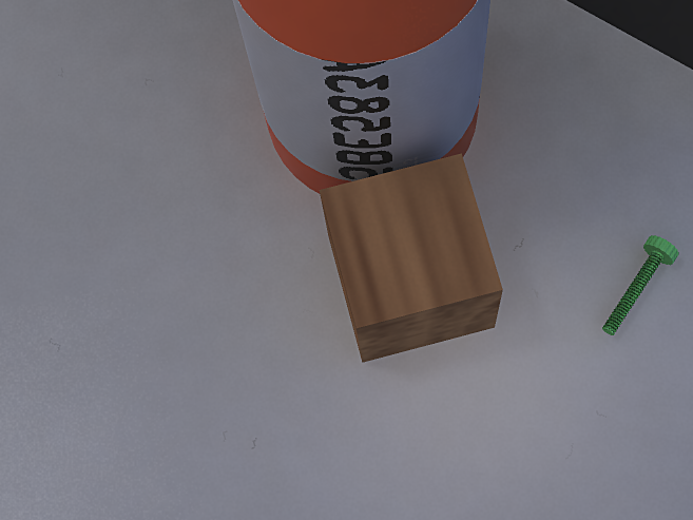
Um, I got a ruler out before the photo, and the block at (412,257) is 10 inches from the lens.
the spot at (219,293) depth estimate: 11.1 inches
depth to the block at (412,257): 10 inches
